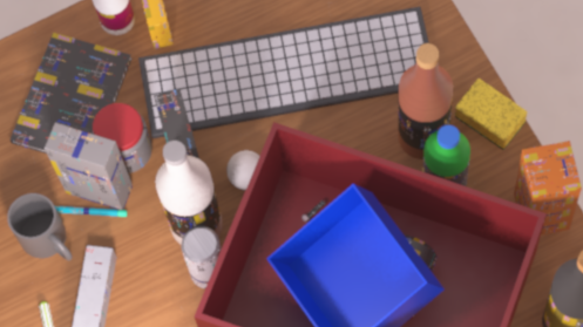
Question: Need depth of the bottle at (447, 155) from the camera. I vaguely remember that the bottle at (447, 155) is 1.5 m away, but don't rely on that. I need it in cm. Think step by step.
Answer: True size: about 6.2 cm
Endpoints: (425, 151), (469, 157)
Apparent size = sqrt((469 - 425)^2 + (157 - 151)^2) = 44 px
Focal length: about 1840 px
Distance from the camera = focal length * true size / apparent size = 1840 * 6.2 / 44 = 259.3 cm
